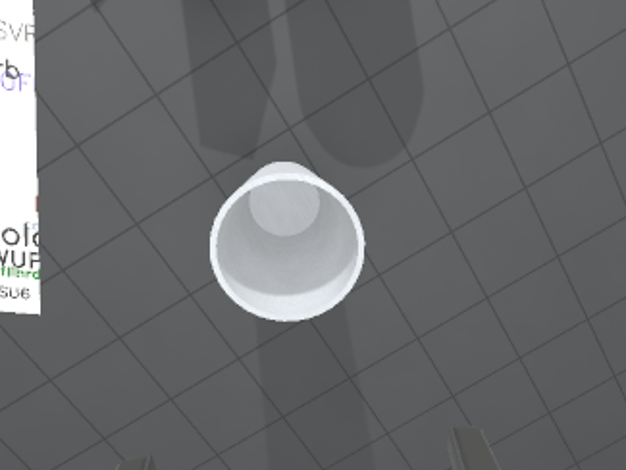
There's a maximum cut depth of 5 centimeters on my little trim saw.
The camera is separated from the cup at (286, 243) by 37.9 centimeters.
